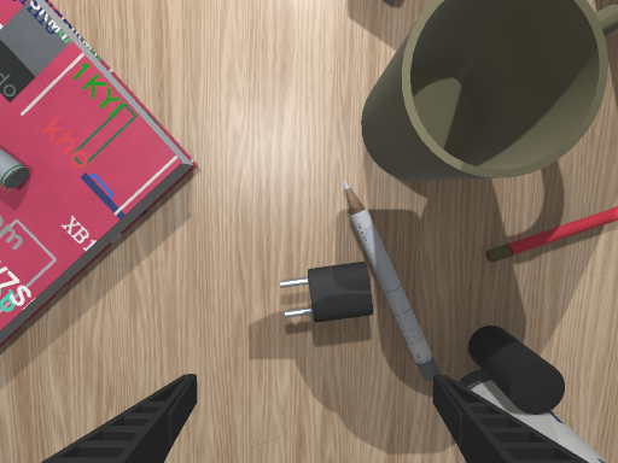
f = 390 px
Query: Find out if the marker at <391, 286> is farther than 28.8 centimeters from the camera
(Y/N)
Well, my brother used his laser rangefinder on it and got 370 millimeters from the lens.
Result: Y
